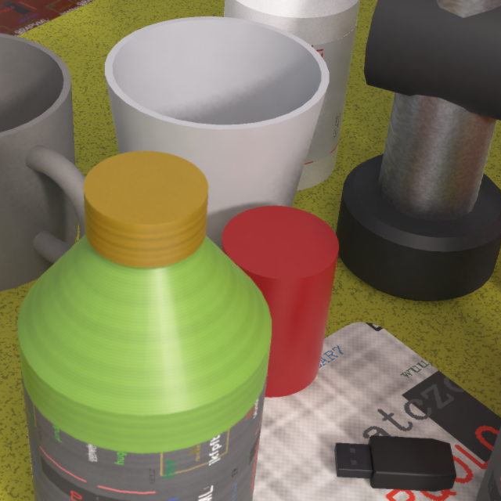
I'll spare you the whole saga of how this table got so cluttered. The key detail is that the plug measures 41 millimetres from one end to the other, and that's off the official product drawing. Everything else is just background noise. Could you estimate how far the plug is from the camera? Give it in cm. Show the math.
True size ≈ 4.1 cm (as stated)
Edge pixels: (335, 459), (454, 466)
Size in pixels = √((454 - 335)² + (466 - 459)²) = 119 px
Focal length ≈ 1010 px
Distance from the camera = focal length × true size / size in pixels = 1010 × 4.1 / 119 = 34.8 cm
